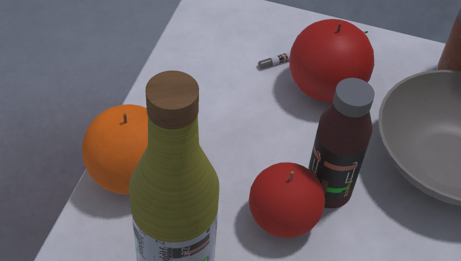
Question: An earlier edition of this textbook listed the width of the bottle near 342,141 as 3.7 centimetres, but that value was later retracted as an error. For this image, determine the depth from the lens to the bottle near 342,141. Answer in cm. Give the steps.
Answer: True size: about 4.3 cm
Edge pixels: (315, 134), (366, 150)
Size in the image = sqrt((366 - 315)^2 + (150 - 134)^2) = 53 px
Focal length: about 680 px
Distance = focal length * true size / size in the image = 680 * 4.3 / 53 = 55.2 cm
